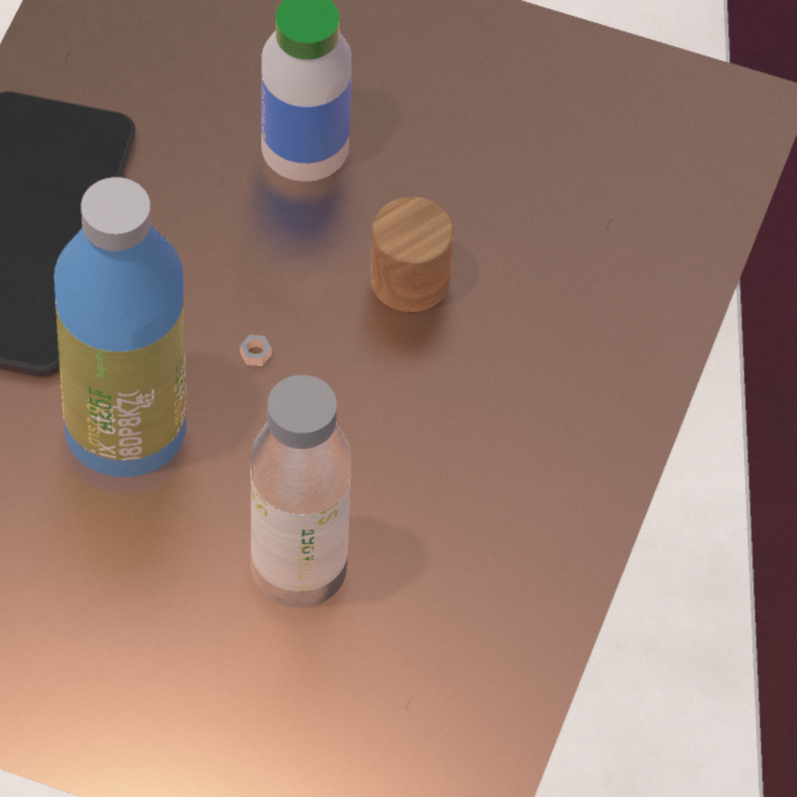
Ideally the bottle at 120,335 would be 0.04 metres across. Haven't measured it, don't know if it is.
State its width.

0.06 metres

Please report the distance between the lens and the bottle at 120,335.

1.99 metres

